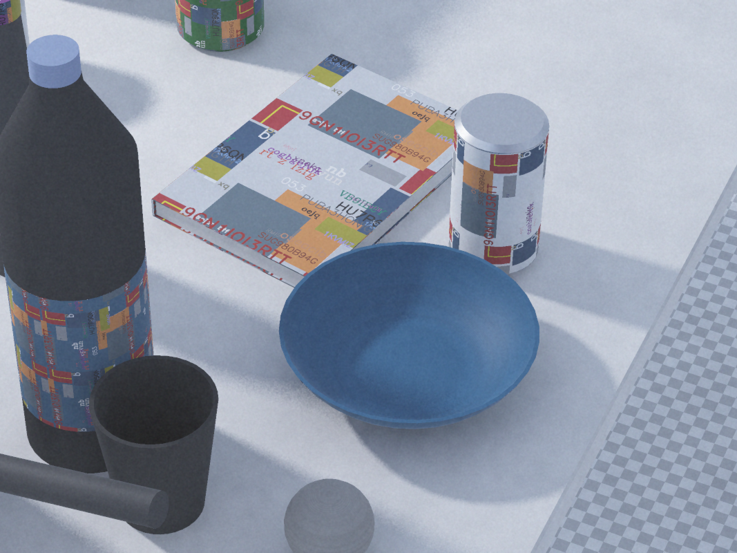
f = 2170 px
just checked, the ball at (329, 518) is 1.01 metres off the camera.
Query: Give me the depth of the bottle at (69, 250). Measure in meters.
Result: 0.98 metres
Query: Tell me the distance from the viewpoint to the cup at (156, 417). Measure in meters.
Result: 1.06 metres
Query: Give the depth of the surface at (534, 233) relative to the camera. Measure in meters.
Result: 1.18 metres
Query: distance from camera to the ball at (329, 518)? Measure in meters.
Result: 1.01 metres
